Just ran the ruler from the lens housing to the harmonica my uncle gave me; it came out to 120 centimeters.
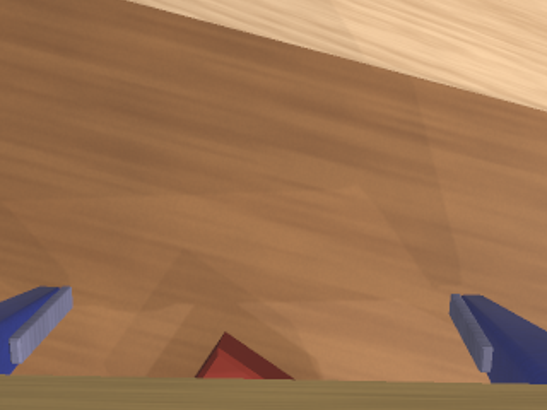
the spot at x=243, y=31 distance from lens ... 15 centimeters
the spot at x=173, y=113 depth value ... 15 centimeters
